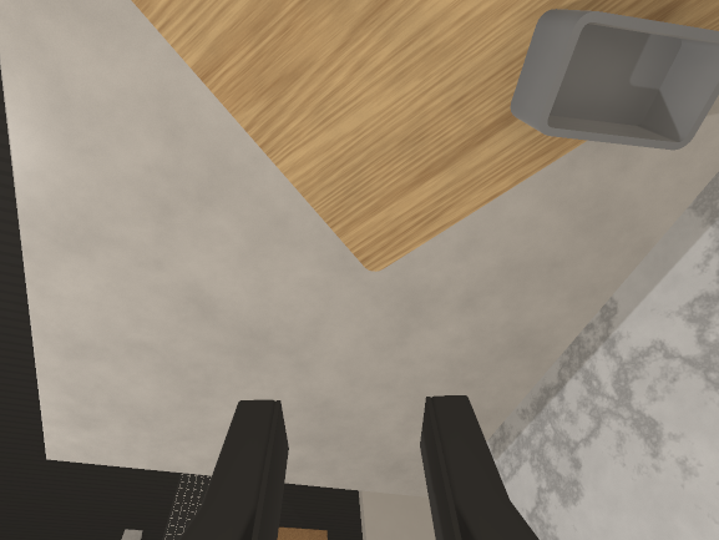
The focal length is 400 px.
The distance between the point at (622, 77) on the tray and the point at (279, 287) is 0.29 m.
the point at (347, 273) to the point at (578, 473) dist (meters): 0.43
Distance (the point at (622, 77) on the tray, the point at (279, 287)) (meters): 0.29
